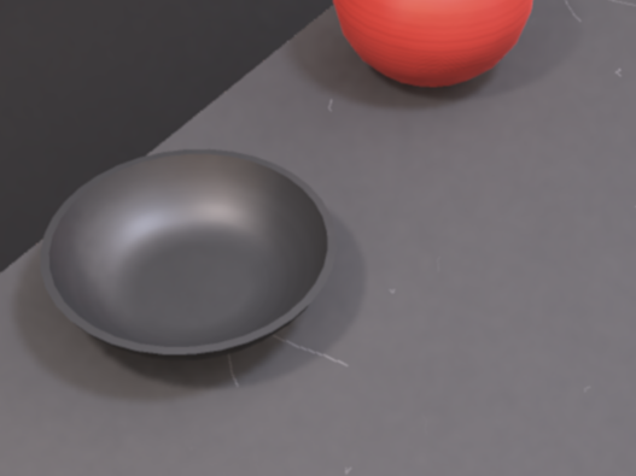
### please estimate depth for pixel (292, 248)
Relative to the camera, pixel (292, 248) sits at a depth of 42 centimetres.

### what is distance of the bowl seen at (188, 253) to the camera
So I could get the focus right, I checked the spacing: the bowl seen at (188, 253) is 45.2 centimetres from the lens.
The range from the camera to the bowl seen at (188, 253) is 45.2 centimetres.

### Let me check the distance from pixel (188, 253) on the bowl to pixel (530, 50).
Going straight from pixel (188, 253) on the bowl to pixel (530, 50) covers 21 centimetres.

